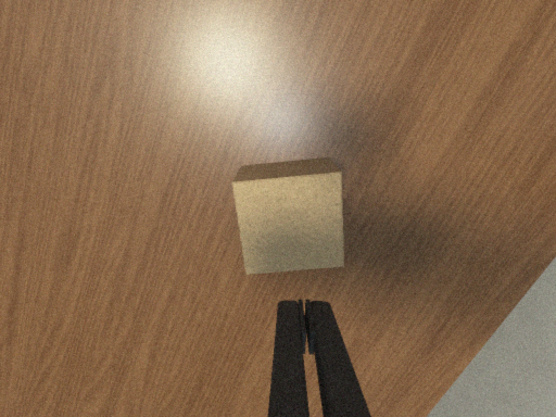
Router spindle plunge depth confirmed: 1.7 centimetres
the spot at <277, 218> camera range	18.1 centimetres
